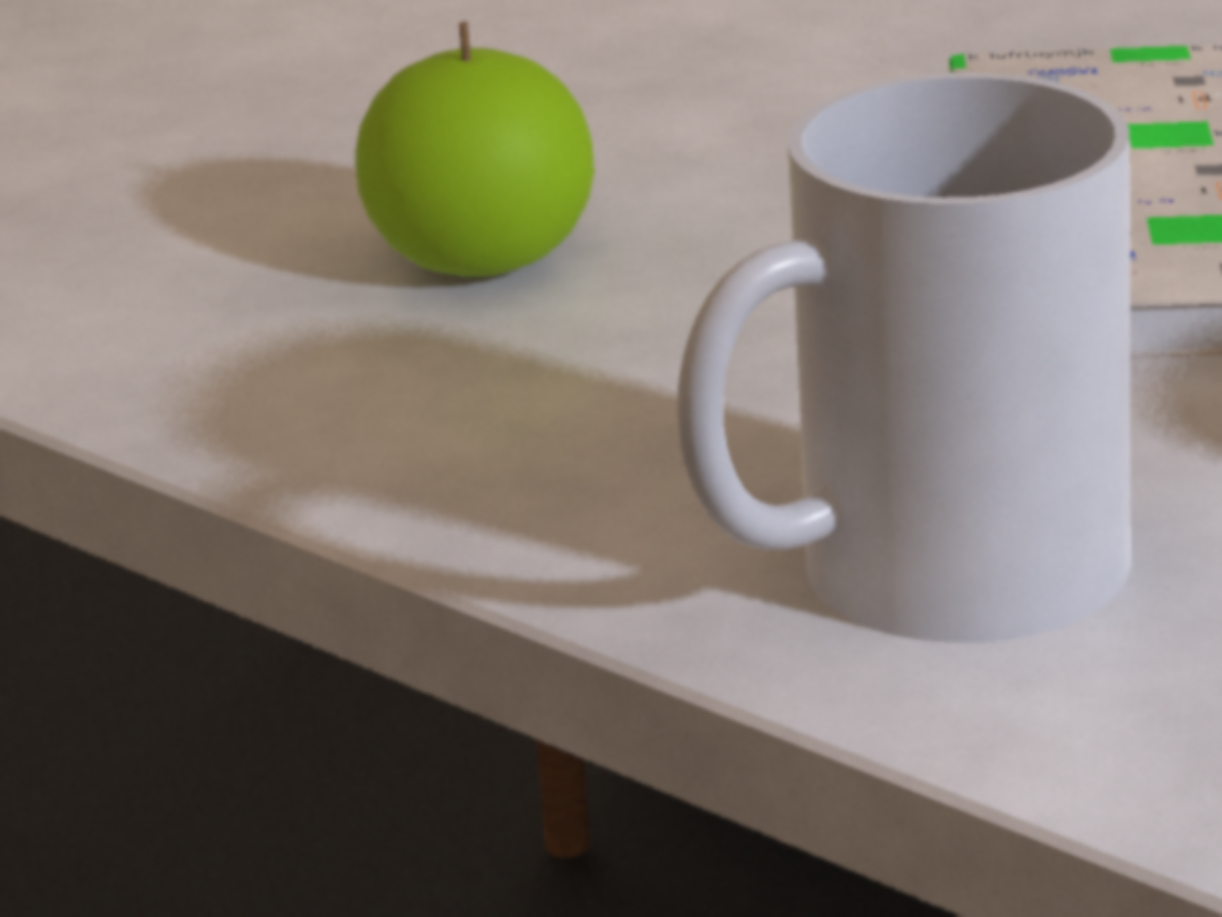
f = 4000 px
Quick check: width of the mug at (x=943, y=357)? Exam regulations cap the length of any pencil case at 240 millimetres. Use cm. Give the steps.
Depth ≈ 86.3 cm
Edge pixels: (682, 357), (1129, 357)
Size in the image = 1129 - 682 = 447 px
Real size = depth * size in the image / focal length = 86.3 * 447 / 4000 = 9.6 cm
